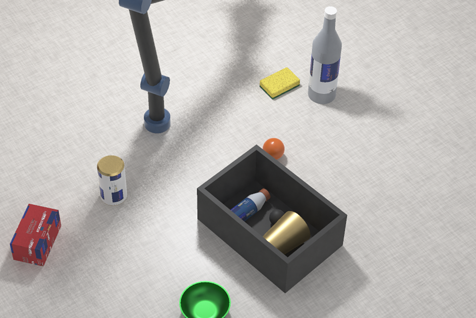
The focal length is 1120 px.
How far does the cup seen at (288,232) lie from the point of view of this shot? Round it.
2.6 metres
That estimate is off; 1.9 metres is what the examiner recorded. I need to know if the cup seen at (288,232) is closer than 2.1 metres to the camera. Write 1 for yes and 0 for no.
1
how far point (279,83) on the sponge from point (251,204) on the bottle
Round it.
0.3 metres
